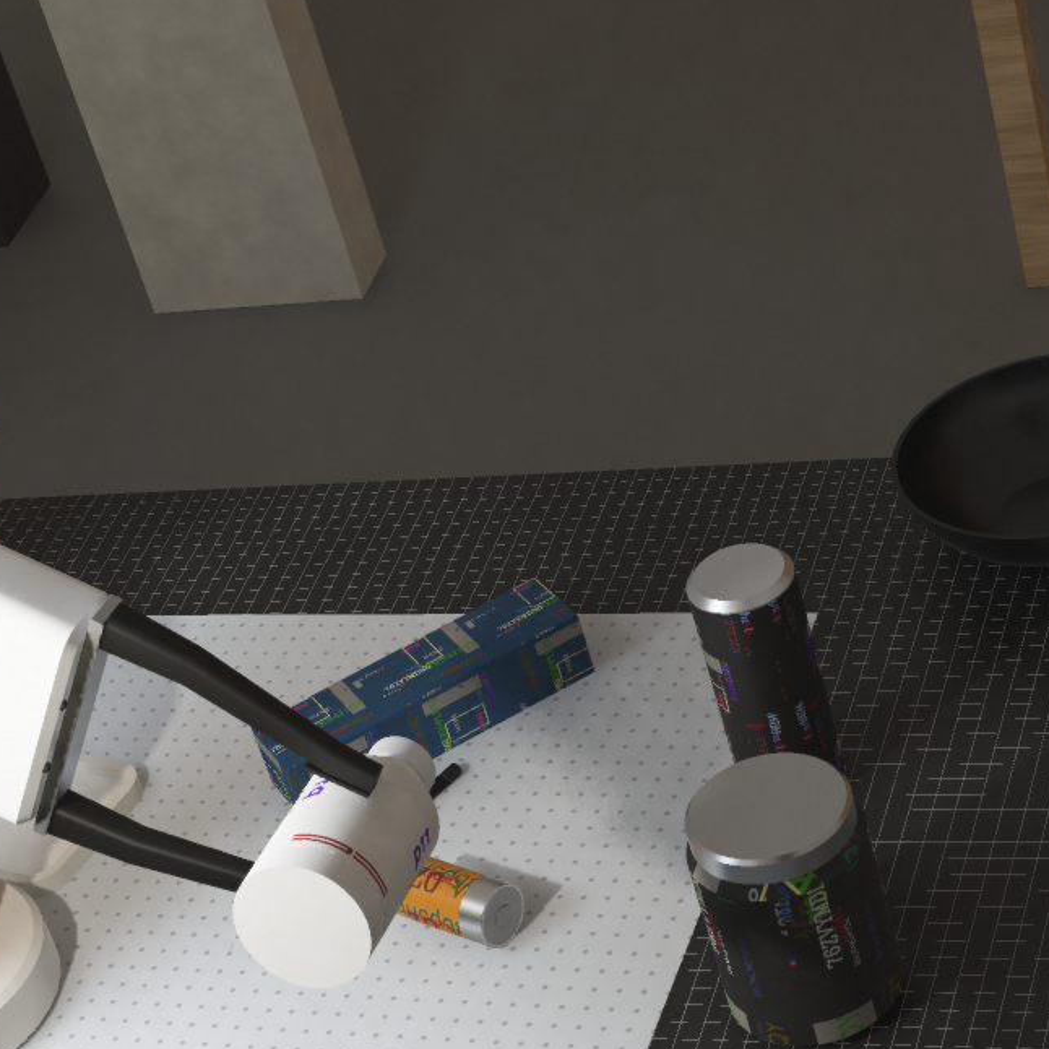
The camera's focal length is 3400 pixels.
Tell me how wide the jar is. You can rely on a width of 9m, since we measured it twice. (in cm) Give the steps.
9m can't be right, so I'll go by the picture.
Distance ≈ 152.3 cm
Edges: (705, 922), (880, 877)
Apparent size = √((880 - 705)² + (922 - 877)²) = 181 px
Real size = distance × apparent size / focal length = 152.3 × 181 / 3400 = 8.1 cm
